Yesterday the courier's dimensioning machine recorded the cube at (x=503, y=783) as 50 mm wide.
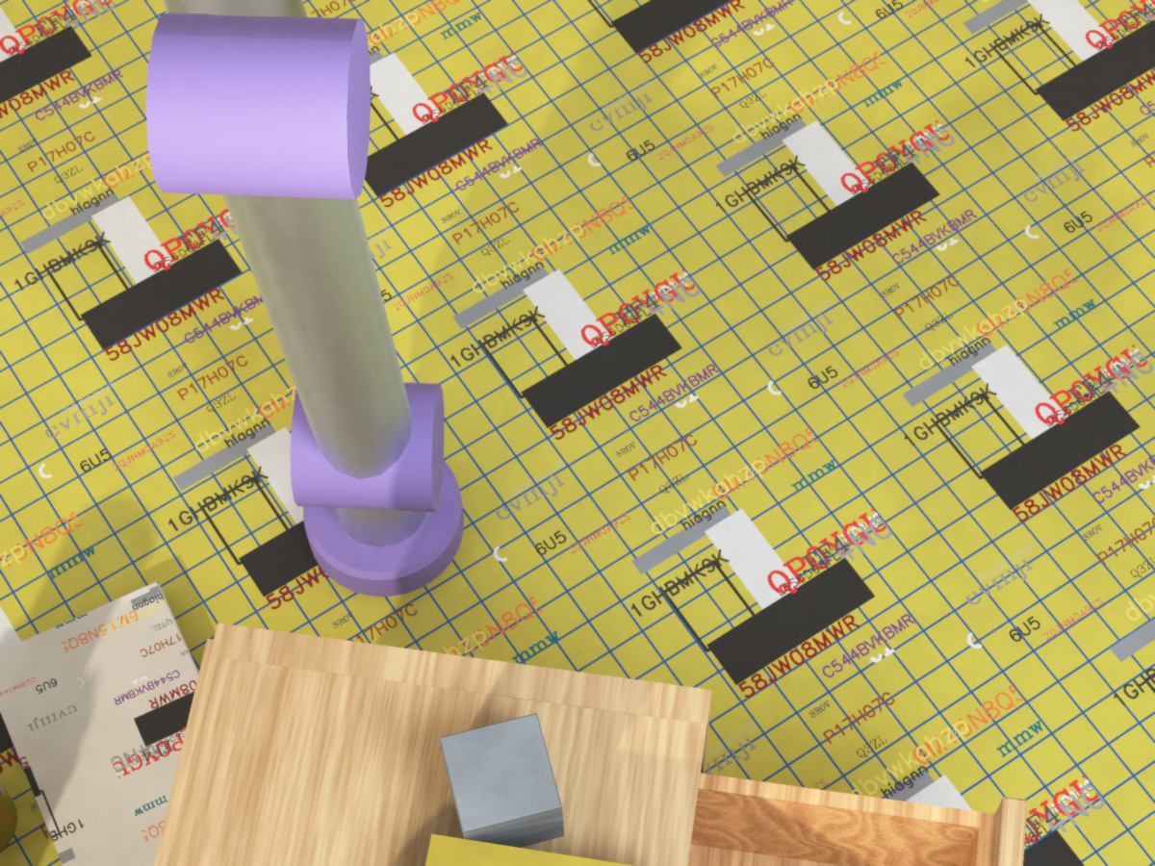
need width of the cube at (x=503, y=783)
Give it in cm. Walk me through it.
Physical size ≈ 5.0 cm (your figure)
Answer: 5.0 cm
